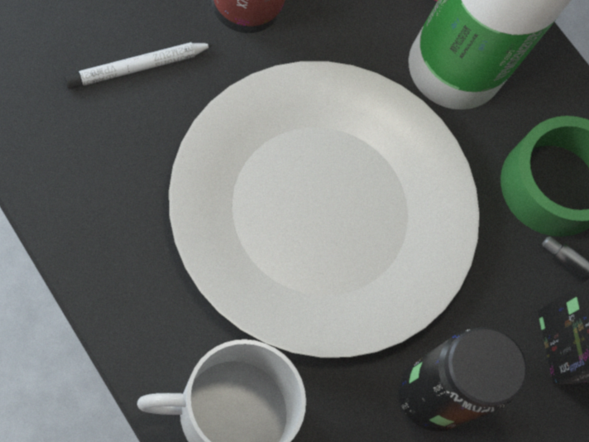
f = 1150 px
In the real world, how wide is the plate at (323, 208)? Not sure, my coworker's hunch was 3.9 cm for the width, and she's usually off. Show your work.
Depth ≈ 99.7 cm
Edge pixels: (169, 208), (477, 208)
Span in the image = 477 - 169 = 308 px
Real span = depth × span in the image / focal length = 99.7 × 308 / 1150 = 26.7 cm
